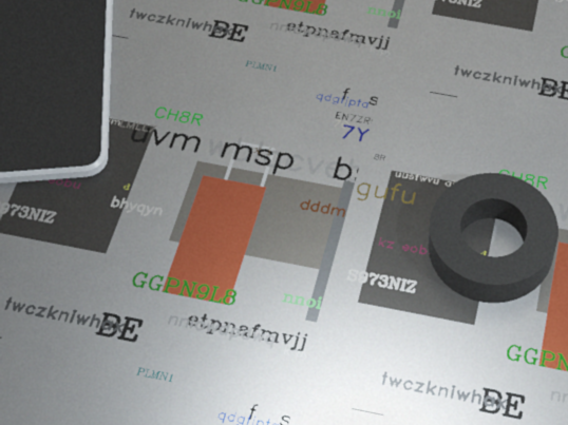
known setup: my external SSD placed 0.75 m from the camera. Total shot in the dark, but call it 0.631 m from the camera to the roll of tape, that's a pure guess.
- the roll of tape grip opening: 0.061 m
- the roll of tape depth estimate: 0.594 m
